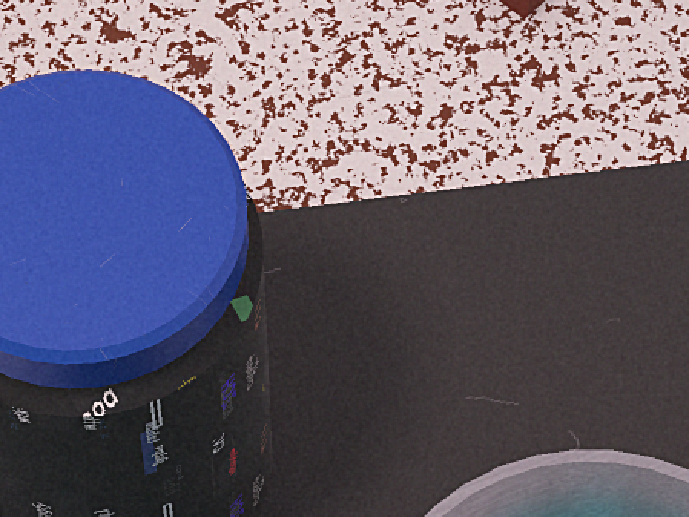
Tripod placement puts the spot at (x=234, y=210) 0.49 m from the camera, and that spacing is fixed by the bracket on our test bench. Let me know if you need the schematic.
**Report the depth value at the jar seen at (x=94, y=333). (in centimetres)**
47.9 cm.

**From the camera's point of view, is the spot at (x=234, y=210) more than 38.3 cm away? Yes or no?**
Yes.

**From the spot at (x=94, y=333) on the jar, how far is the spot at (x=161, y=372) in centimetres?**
1.6 cm.

